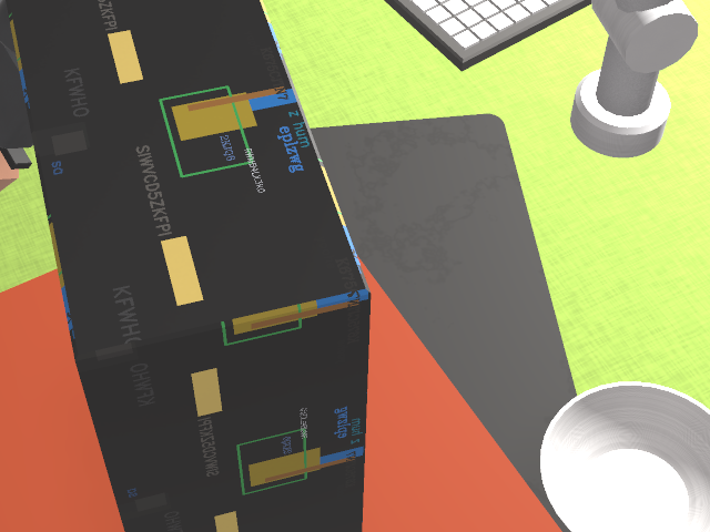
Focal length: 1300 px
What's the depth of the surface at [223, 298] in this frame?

0.245 m

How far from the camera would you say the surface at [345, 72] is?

1.104 m

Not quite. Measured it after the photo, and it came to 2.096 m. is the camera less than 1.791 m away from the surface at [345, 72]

no

